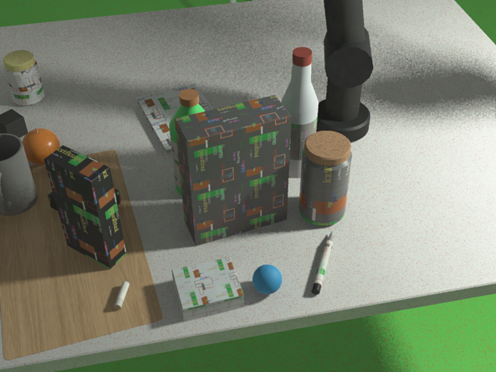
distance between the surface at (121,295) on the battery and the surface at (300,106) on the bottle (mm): 399
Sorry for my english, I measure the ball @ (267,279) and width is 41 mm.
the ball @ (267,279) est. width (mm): 41
